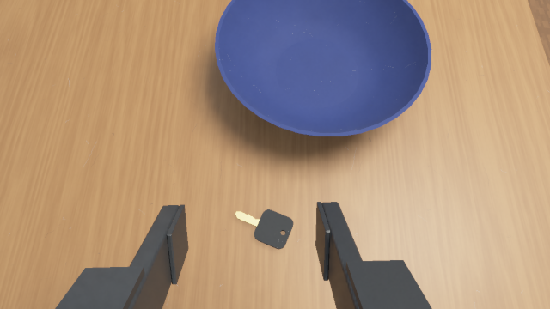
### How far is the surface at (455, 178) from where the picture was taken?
I'd estimate 321 millimeters.

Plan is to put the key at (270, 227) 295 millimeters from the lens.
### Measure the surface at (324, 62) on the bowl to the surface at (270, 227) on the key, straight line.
Straight line: 163 millimeters.

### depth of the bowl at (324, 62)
Close to 363 millimeters.

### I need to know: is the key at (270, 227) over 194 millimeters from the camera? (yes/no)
Yes

